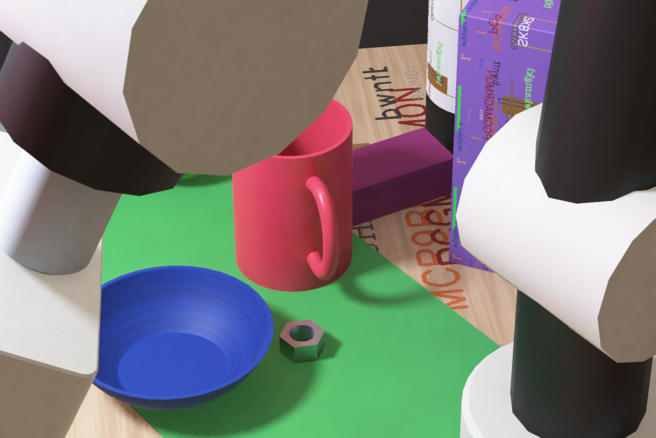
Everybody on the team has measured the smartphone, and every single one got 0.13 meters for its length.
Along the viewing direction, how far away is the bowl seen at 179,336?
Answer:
1.24 meters
